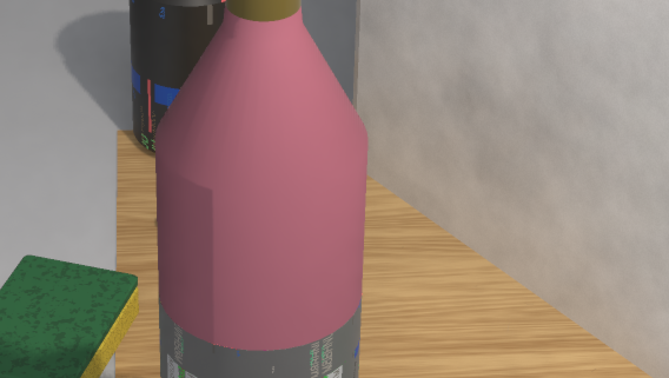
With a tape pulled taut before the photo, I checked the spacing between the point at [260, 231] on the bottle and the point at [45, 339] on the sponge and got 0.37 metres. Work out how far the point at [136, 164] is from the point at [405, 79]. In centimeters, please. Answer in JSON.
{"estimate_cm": 24.1}
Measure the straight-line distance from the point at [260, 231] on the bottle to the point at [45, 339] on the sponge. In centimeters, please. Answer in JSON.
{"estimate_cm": 37}
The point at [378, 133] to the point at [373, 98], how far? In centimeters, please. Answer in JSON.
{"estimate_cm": 3}
